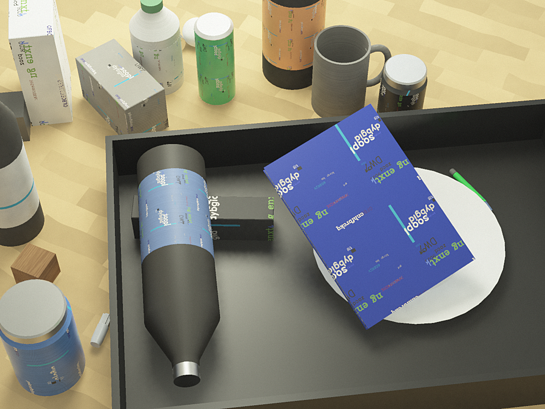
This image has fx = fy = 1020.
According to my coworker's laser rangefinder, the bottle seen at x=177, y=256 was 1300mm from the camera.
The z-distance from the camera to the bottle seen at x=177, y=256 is 1300mm.
